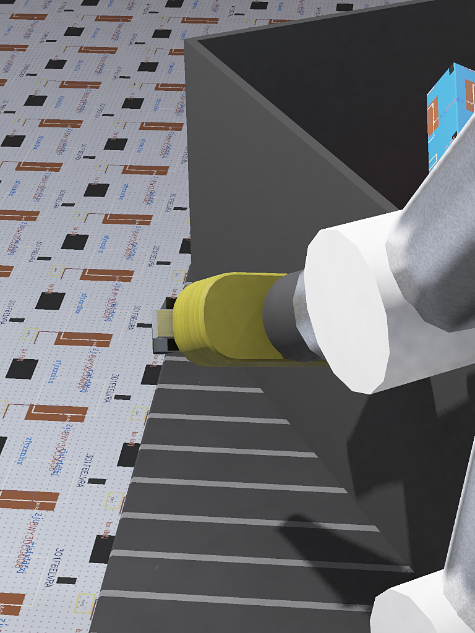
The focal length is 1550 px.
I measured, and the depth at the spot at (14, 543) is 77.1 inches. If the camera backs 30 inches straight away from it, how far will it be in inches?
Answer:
That would be 107.1 inches.
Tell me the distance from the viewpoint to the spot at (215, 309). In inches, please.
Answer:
That's 31.2 inches.
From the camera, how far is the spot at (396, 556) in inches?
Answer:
Depth: 37.3 inches.
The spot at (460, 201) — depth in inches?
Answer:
23.1 inches from the camera.
